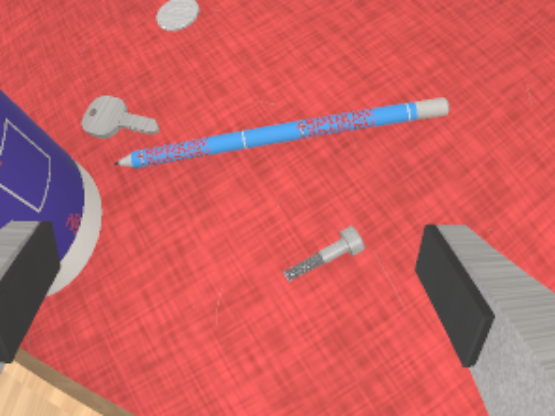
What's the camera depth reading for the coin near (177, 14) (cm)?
Roughly 21.5 cm from the viewpoint.

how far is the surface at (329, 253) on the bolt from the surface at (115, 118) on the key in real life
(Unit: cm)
The distance is about 11 cm.

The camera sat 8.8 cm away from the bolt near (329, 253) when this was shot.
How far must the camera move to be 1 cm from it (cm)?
That comes to 7.8 cm.

